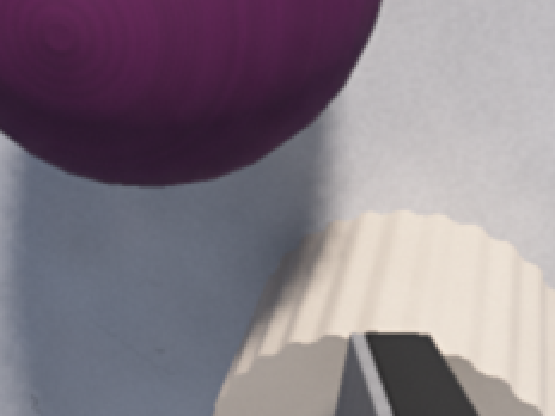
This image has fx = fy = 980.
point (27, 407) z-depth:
15 cm
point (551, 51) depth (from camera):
11 cm
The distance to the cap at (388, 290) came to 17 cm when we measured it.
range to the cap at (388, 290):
17 cm
